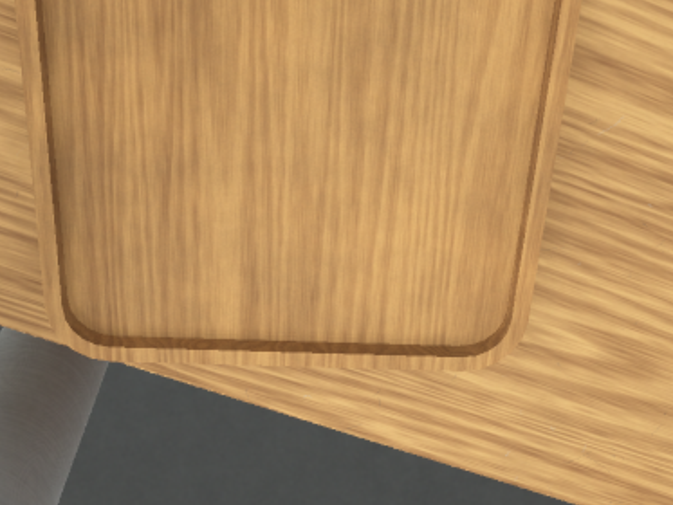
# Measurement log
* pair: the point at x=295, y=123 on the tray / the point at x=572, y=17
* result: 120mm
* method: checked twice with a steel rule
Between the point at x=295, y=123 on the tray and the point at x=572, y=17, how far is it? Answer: Straight line: 120mm.
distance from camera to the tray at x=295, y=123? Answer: The camera is 370mm from the tray at x=295, y=123.
